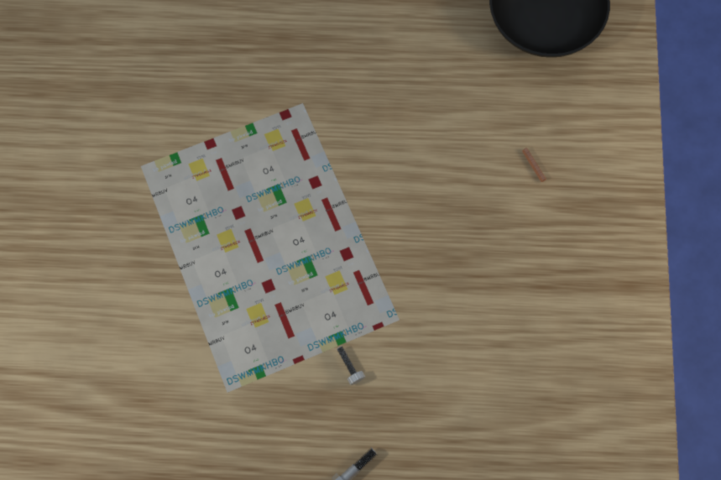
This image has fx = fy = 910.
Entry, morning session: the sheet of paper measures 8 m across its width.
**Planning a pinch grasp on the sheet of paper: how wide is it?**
Roughly 8 in. The 8 m figure must have the wrong number or unit.

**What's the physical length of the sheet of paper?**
It's 12 in long.

